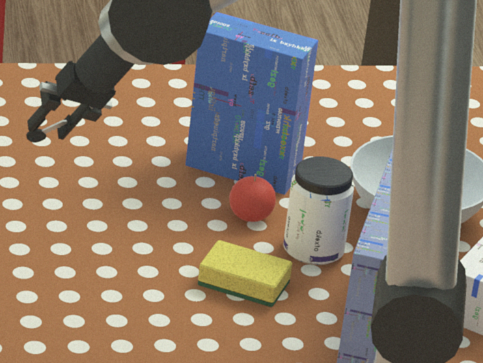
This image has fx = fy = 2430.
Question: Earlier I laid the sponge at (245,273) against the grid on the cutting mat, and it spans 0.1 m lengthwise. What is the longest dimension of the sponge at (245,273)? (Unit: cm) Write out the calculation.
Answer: Physical size: about 10.0 cm (given)
So the length is 10.0 cm.
